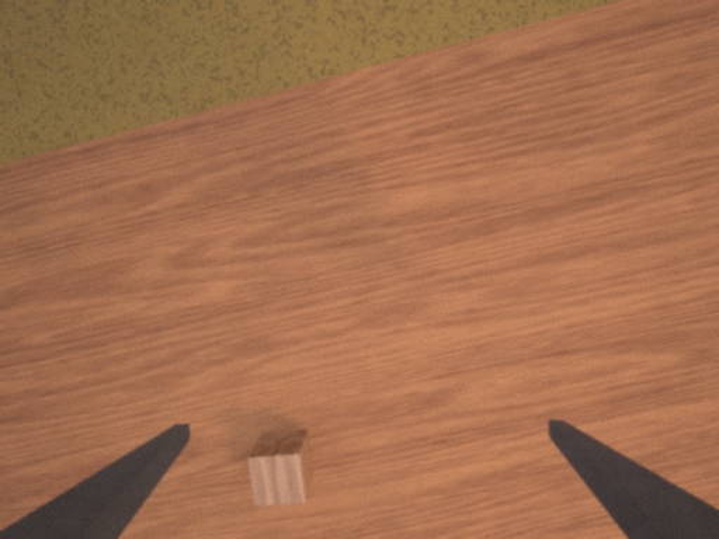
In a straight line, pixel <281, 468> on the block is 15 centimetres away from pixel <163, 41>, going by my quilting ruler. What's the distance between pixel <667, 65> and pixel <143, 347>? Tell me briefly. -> As the crow flies, pixel <667, 65> to pixel <143, 347> is 20.5 centimetres.
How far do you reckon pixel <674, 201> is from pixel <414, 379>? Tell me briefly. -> Pixel <674, 201> and pixel <414, 379> are 10.8 centimetres apart.
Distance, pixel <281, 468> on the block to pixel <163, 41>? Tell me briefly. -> Pixel <281, 468> on the block and pixel <163, 41> are 15 centimetres apart.
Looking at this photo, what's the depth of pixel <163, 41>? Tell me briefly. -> The distance between the lens and pixel <163, 41> is 15.3 centimetres.
